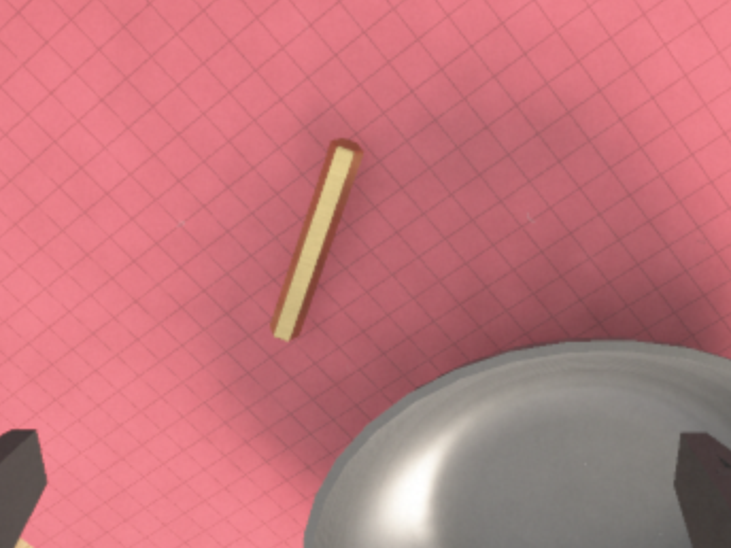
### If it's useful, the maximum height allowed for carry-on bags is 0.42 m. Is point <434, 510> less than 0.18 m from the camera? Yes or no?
No.

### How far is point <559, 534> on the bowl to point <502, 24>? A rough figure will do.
0.16 m.

